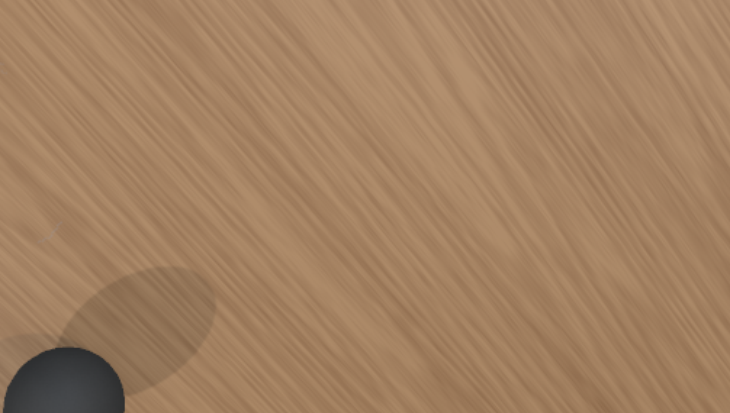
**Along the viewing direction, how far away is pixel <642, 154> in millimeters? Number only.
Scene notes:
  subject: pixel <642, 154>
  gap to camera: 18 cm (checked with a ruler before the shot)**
180

